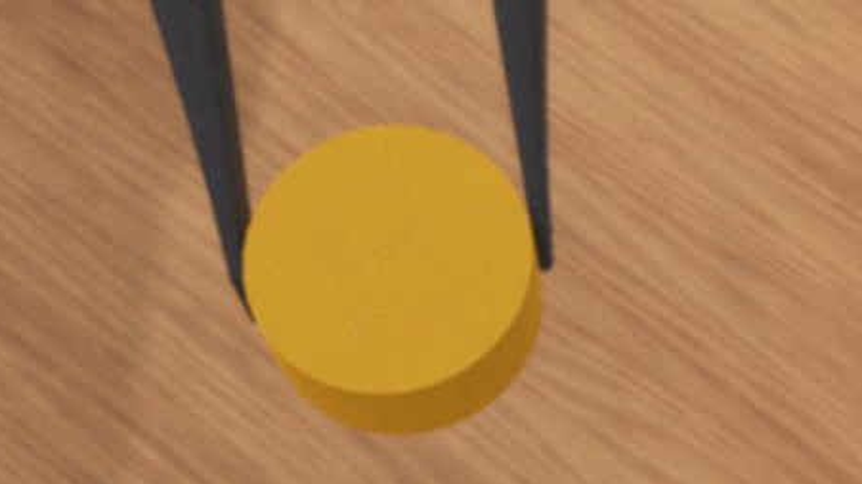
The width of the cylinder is 45 mm.
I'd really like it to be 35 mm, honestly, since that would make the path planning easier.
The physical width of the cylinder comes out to 45 mm.
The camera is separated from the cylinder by 366 mm.
